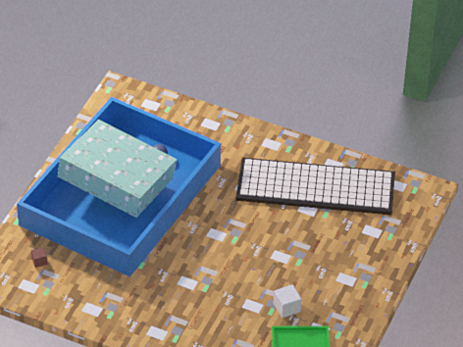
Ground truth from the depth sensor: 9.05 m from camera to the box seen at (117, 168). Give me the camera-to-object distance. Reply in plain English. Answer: Depth: 9.05 m.
